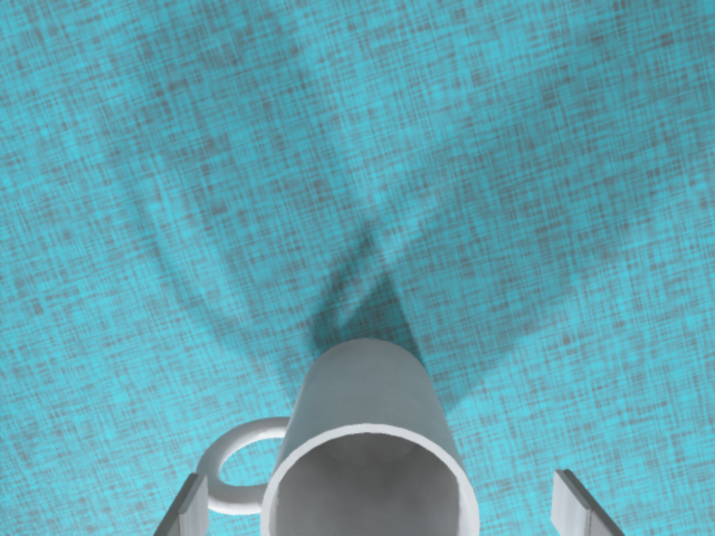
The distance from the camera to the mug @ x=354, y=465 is 245 millimeters.
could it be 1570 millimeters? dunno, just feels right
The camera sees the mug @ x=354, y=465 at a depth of 245 millimeters.
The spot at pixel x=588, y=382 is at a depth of 241 millimeters.
